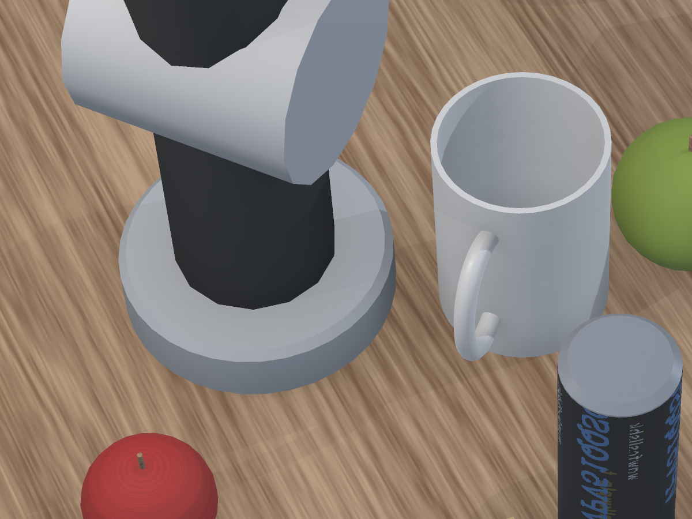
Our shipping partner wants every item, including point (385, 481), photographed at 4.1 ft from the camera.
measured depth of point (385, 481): 4.6 ft
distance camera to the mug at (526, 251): 4.5 ft
